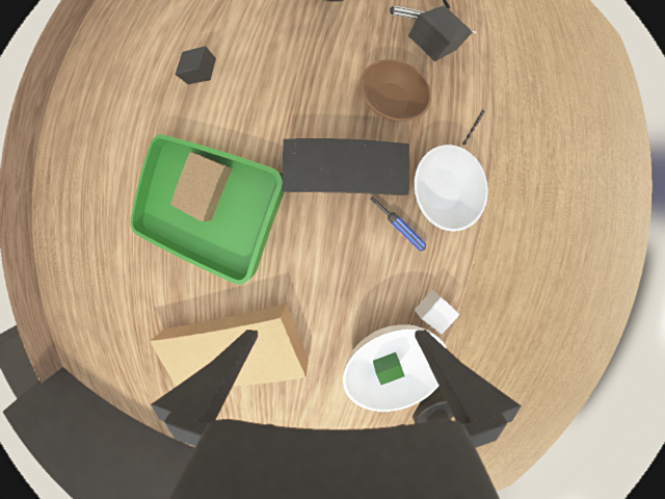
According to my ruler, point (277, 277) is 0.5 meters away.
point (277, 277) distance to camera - 0.5 meters
